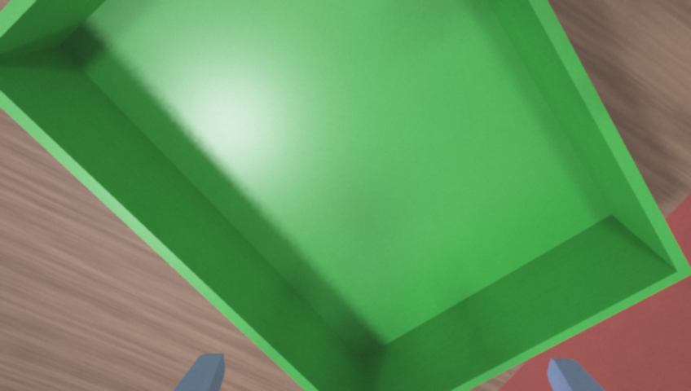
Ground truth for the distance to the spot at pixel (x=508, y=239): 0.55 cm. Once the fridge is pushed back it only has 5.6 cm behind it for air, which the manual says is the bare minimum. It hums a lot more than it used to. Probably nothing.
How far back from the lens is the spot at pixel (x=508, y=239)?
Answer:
It looks closer to 29.5 cm, so I'd double-check that 0.55 cm.
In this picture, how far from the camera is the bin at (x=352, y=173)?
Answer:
It's 27.6 cm away.
